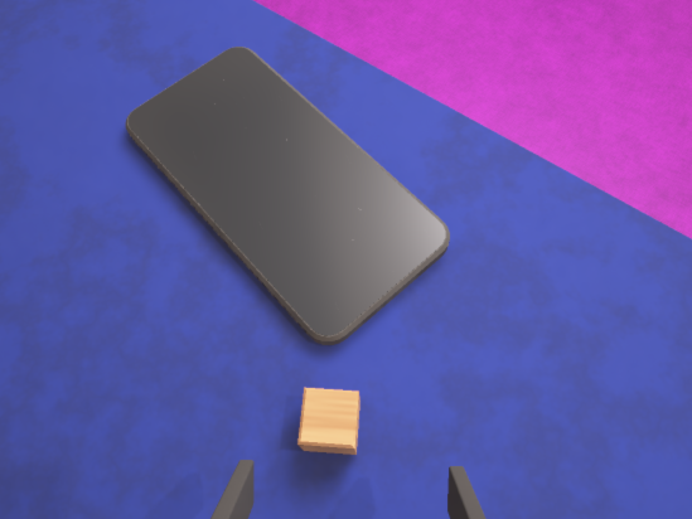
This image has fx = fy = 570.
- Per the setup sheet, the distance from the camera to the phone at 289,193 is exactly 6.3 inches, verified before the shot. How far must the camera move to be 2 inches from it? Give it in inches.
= 4.3
